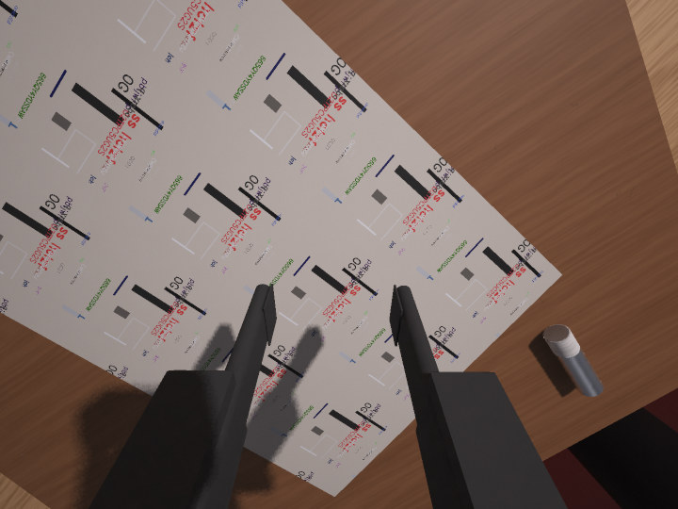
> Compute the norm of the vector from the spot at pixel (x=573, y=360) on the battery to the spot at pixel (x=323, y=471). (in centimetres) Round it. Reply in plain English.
My estimate is 17 centimetres.
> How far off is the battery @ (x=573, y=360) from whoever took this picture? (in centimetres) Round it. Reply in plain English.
Somewhere near 18 centimetres.
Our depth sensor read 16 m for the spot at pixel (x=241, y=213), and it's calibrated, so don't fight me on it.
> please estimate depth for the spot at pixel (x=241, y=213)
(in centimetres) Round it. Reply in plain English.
It looks closer to 16 centimetres, so I'd double-check that 16 m.
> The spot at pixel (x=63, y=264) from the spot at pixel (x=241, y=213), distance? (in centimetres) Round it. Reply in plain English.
Looks like 10 centimetres.
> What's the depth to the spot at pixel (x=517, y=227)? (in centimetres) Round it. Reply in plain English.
The spot at pixel (x=517, y=227) sits about 17 centimetres away.
